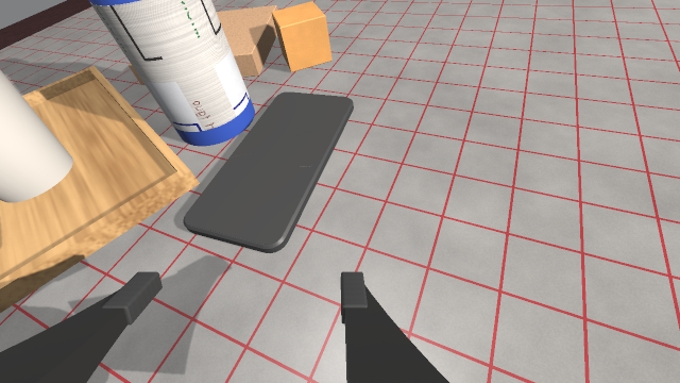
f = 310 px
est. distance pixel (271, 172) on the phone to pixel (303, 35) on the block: 156 mm
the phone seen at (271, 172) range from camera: 209 mm
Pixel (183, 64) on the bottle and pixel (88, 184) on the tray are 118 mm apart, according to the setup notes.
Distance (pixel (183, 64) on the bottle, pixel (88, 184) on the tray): 118 mm
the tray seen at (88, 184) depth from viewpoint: 225 mm
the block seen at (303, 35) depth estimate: 278 mm
